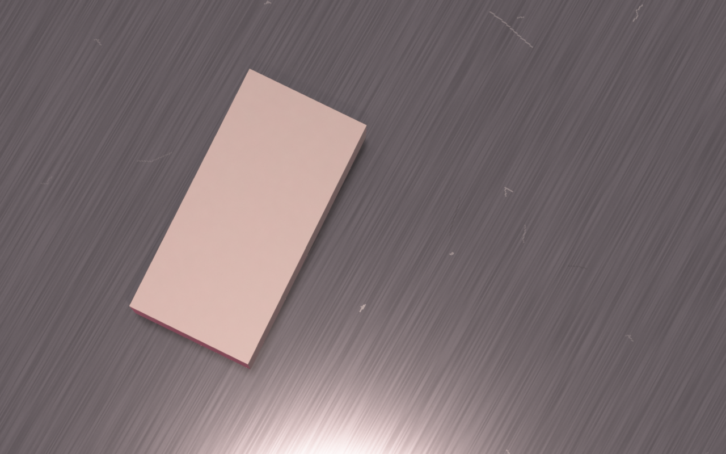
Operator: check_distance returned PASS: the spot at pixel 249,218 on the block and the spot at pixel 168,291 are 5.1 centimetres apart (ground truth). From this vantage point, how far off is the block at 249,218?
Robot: 104.7 centimetres
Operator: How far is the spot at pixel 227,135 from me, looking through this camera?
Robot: 105.3 centimetres
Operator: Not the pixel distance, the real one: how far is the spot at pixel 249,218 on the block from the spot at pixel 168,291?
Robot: 5.1 centimetres
